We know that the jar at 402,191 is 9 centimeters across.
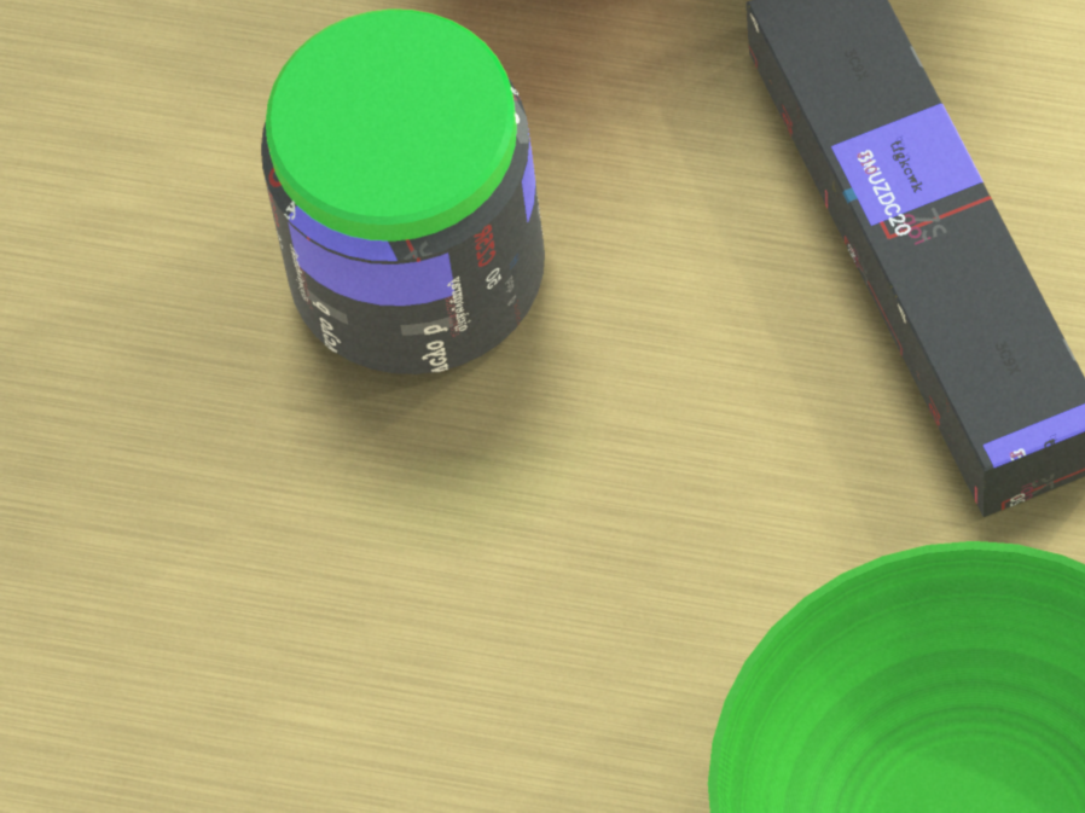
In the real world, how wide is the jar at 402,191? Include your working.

Physical size ≈ 9.0 cm (given)
So the width is 9.0 cm.
